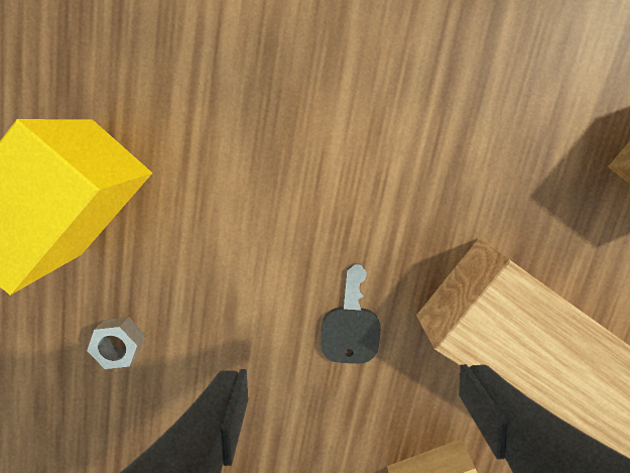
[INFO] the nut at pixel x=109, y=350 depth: 19.5 centimeters
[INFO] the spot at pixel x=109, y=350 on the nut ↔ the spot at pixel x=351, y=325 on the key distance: 10.9 centimeters
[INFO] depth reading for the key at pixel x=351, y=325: 19.4 centimeters
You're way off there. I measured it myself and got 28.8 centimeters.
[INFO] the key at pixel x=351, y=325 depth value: 28.8 centimeters
